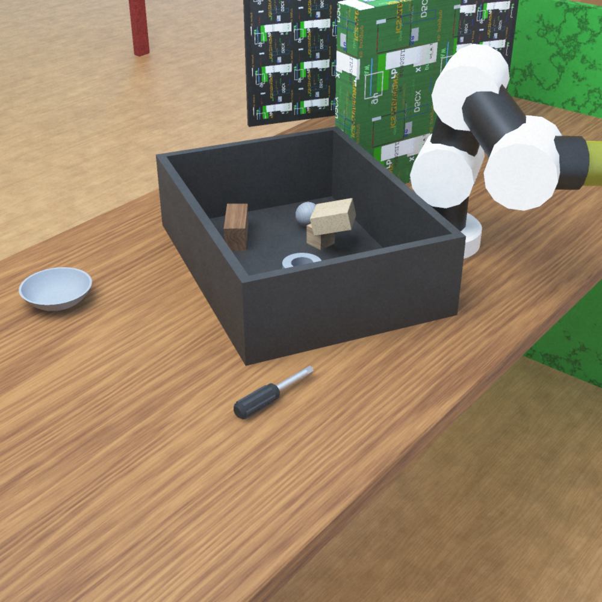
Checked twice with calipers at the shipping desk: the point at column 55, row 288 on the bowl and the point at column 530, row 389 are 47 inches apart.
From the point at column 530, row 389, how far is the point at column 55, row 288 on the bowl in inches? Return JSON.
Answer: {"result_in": 47}
